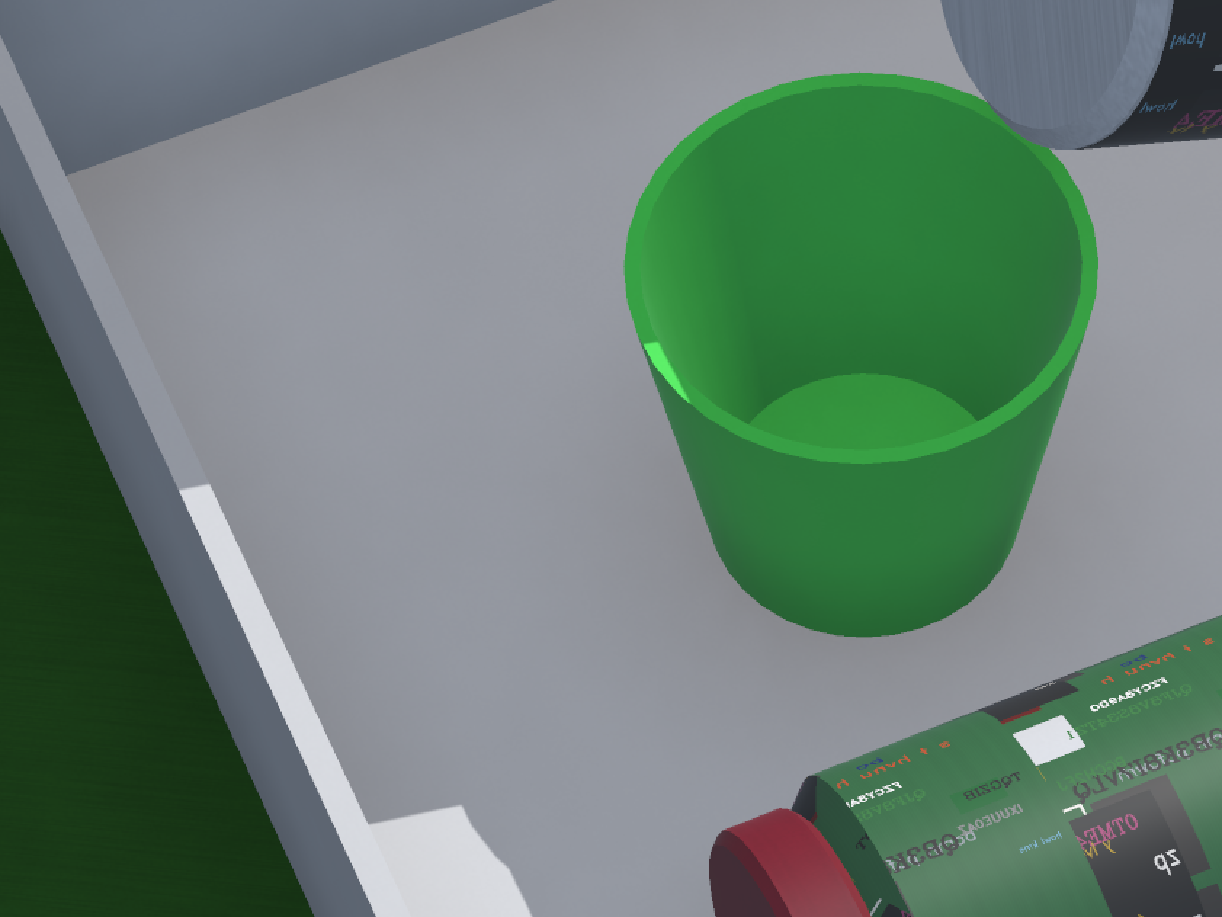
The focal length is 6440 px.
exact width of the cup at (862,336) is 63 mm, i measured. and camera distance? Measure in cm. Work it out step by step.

Physical size = 6.3 cm (as stated)
Edges: (625, 273), (1056, 416)
Size in the image = √((1056 - 625)² + (416 - 273)²) = 454 px
Distance from the camera = focal length × physical size / size in the image = 6440 × 6.3 / 454 = 89.4 cm
